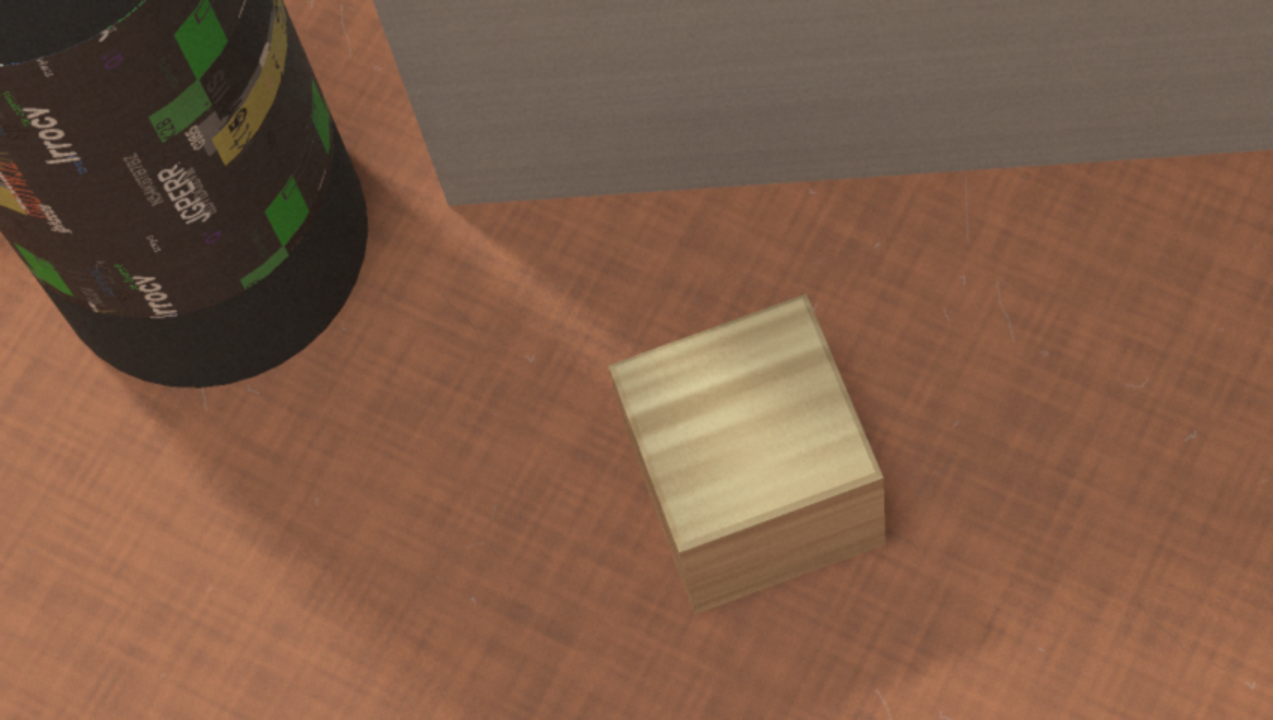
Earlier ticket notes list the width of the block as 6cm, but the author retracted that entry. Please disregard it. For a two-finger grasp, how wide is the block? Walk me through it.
Depth ~ 53.7 cm
Edge pixels: (649, 491), (856, 414)
Size in pixels = sqrt((856 - 649)**2 + (491 - 414)**2) = 221 px
Focal length ~ 2620 px
Real size = depth * size in pixels / focal length = 53.7 * 221 / 2620 = 4.5 cm
